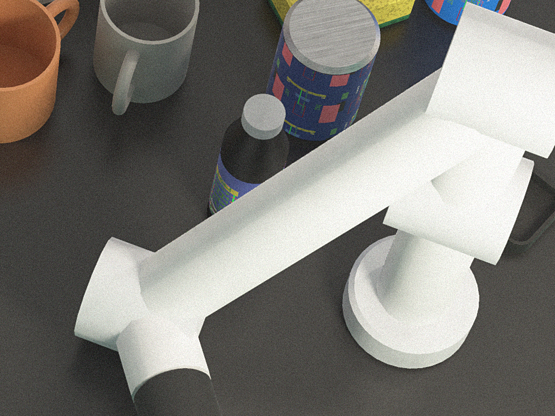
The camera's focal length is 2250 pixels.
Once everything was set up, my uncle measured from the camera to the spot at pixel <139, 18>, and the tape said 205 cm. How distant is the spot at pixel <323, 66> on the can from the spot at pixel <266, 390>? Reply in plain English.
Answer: Straight line: 28 cm.
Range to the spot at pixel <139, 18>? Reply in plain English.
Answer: That's 205 cm.
